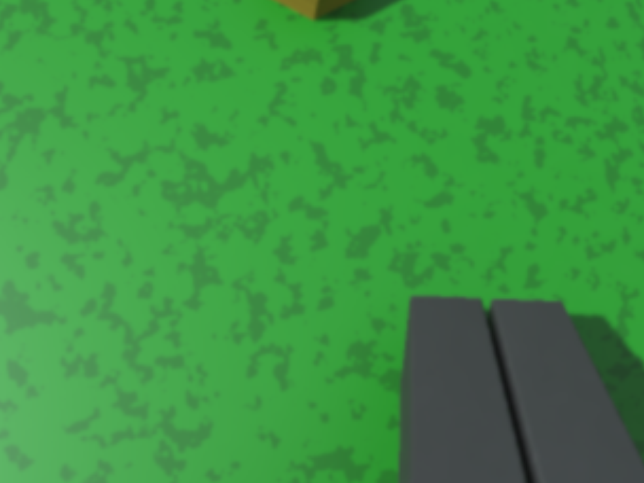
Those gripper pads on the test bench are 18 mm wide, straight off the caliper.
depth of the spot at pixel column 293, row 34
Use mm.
roughly 109 mm

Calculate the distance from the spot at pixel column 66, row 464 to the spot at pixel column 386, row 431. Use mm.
roughly 36 mm

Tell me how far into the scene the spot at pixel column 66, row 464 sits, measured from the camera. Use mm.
roughly 92 mm

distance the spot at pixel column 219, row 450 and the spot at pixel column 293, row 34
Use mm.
roughly 54 mm

